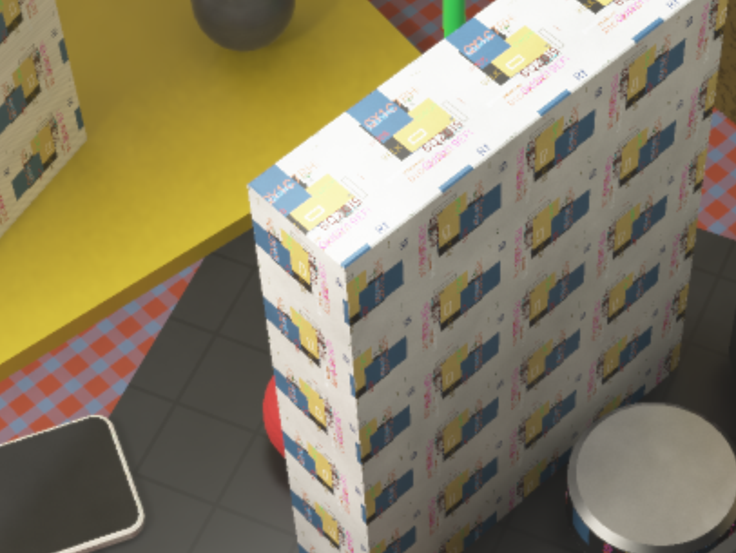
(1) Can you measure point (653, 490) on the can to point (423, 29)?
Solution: about 13.3 inches
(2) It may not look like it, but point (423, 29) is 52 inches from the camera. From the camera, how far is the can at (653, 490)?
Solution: about 43.2 inches
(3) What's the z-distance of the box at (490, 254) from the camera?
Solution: about 36.8 inches
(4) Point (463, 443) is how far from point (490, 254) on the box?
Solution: about 5.3 inches
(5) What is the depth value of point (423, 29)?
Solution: 52 inches
